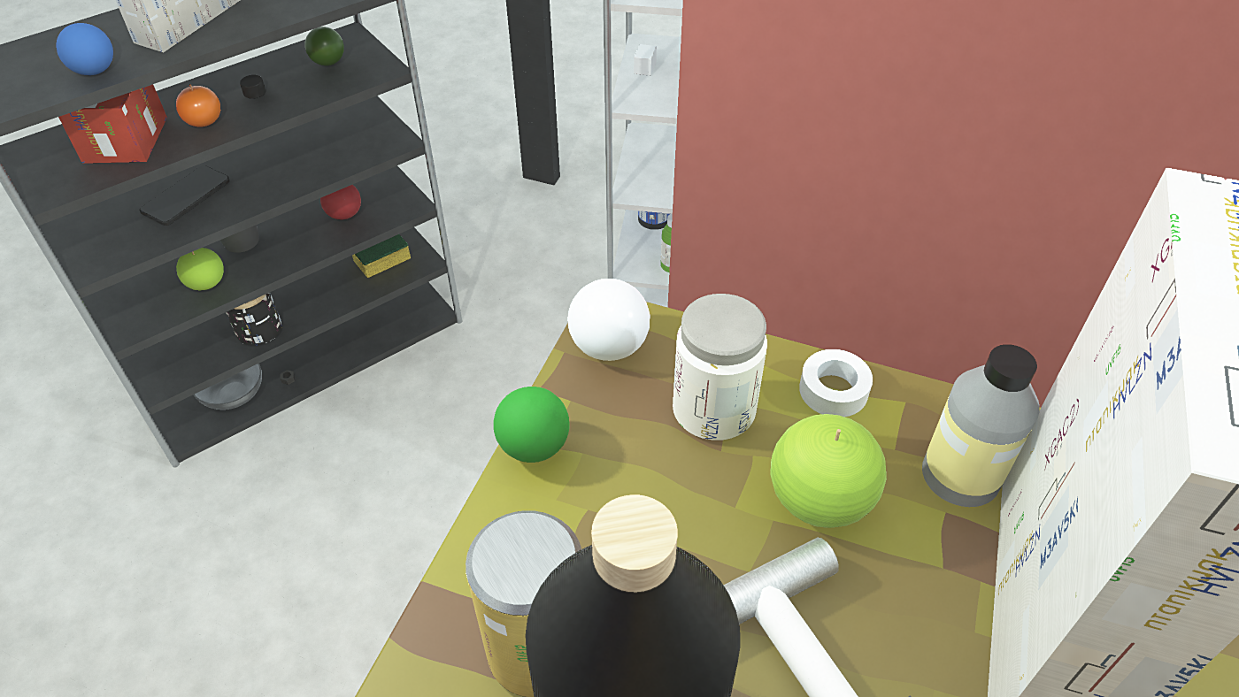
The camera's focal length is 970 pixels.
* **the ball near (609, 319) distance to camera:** 75 centimetres
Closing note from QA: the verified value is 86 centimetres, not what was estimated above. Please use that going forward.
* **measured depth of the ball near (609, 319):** 86 centimetres
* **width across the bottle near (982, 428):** 6 centimetres
